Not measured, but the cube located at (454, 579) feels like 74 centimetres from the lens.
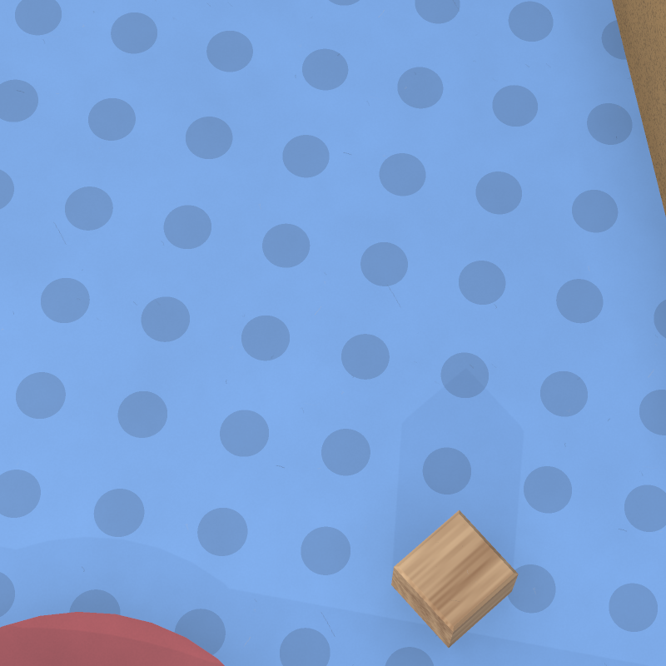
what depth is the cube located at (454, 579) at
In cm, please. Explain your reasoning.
Actual size ≈ 4.4 cm
Edges: (416, 611), (490, 544)
Apparent size = √((490 - 416)² + (611 - 544)²) = 100 px
Focal length ≈ 2160 px
Depth = focal length × actual size / apparent size = 2160 × 4.4 / 100 = 95.0 cm
